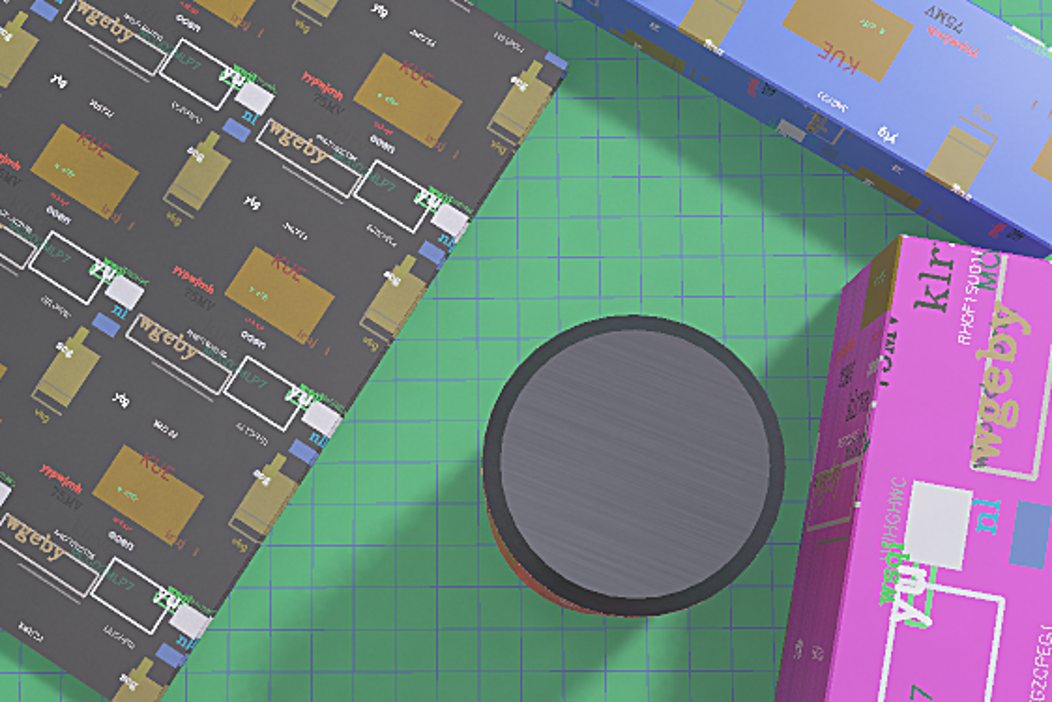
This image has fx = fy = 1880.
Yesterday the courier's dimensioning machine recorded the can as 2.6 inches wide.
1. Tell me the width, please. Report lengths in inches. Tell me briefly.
2.6 inches, going by the figure you gave.
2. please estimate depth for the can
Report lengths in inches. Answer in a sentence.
It's 16 inches away.
